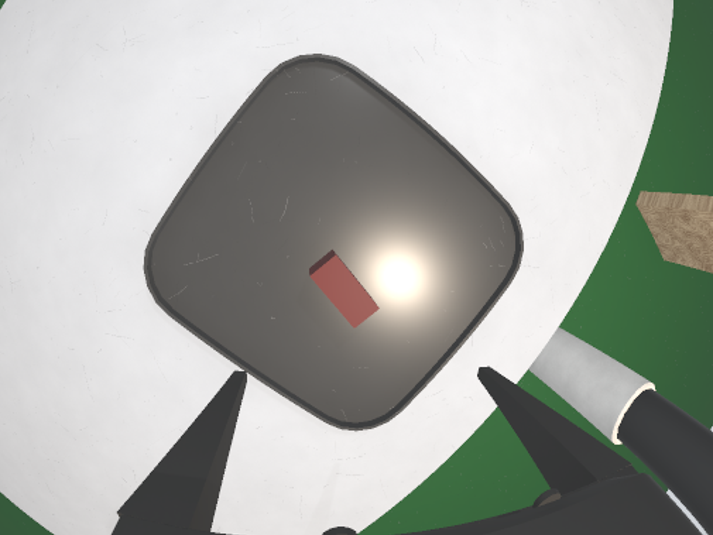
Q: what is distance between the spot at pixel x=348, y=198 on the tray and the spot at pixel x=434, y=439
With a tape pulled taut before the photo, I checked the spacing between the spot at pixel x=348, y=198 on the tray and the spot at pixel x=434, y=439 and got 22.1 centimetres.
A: 22.1 centimetres
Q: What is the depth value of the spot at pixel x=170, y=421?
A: 23.6 centimetres
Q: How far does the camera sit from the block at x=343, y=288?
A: 20.7 centimetres
